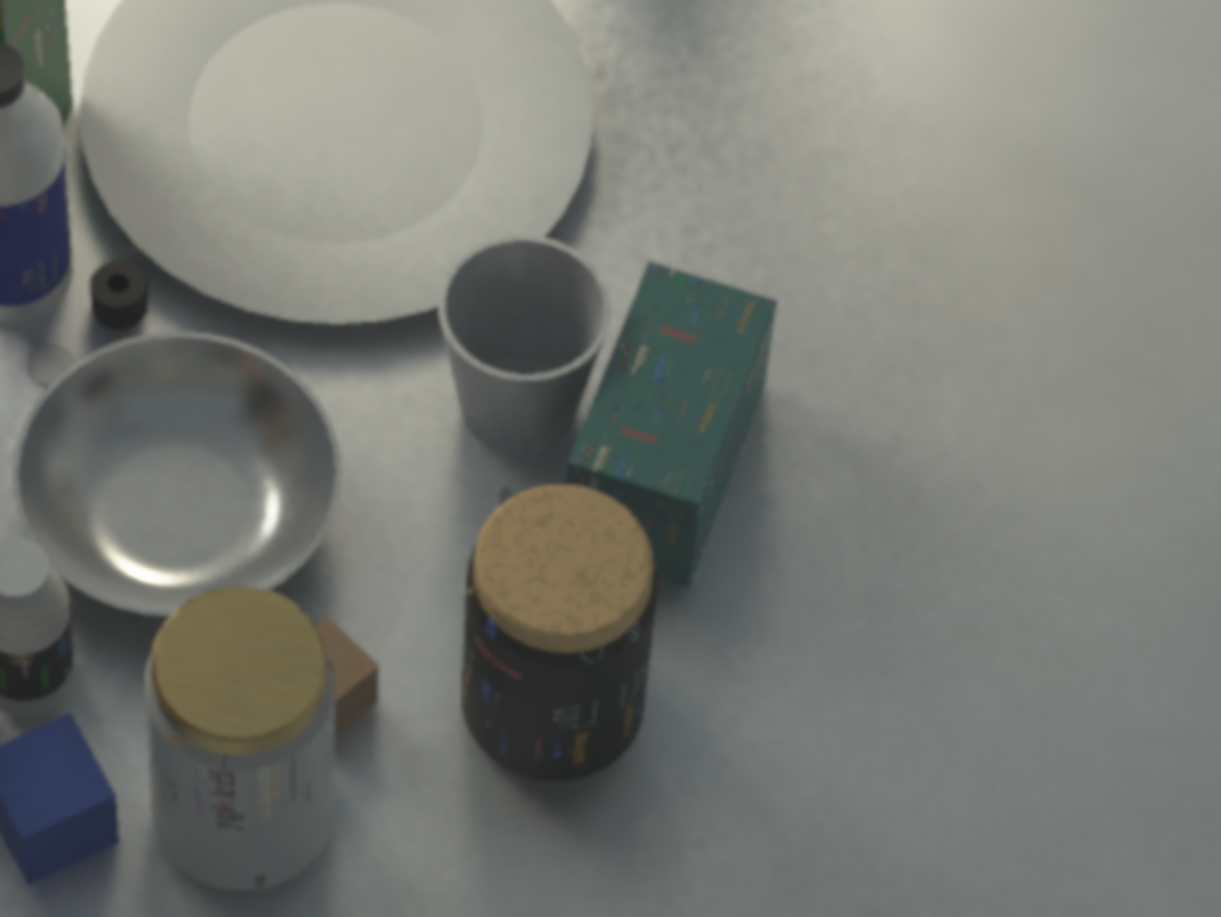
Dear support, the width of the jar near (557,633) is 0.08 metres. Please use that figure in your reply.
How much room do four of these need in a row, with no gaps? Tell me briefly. That comes to 0.32 metres.
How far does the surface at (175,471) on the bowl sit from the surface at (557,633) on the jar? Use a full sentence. Measured in 3D, the distance from the surface at (557,633) on the jar to the surface at (175,471) on the bowl is 0.26 metres.
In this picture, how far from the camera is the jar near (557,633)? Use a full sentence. The camera is separated from the jar near (557,633) by 1.98 metres.
